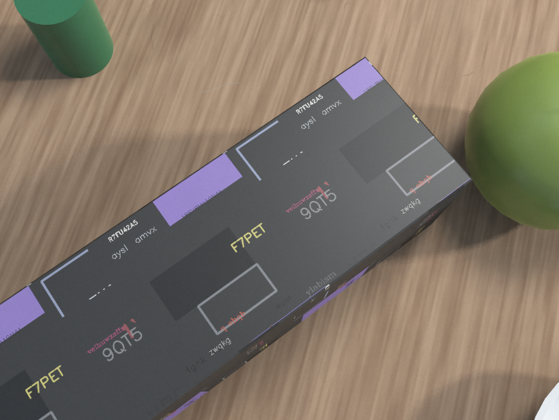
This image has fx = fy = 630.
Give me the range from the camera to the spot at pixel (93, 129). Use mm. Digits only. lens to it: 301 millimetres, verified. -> 301
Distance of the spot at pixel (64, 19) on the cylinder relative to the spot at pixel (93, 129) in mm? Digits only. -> 56
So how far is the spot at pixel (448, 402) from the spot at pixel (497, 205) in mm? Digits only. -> 86
